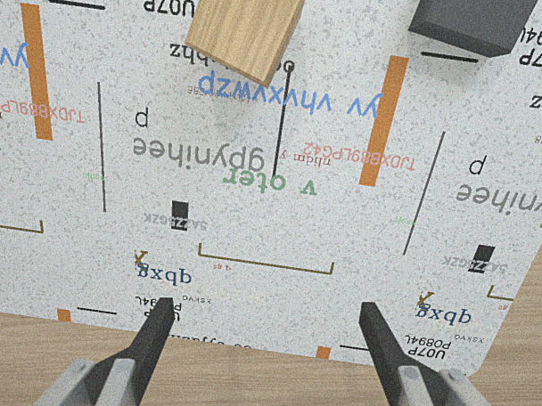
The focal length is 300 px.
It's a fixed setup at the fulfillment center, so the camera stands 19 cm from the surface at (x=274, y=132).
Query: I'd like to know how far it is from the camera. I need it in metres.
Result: 0.19 m
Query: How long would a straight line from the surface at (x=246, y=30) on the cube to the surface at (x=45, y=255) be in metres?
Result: 0.219 m
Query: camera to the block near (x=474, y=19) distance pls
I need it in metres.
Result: 0.152 m
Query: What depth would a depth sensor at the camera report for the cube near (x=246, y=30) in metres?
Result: 0.135 m
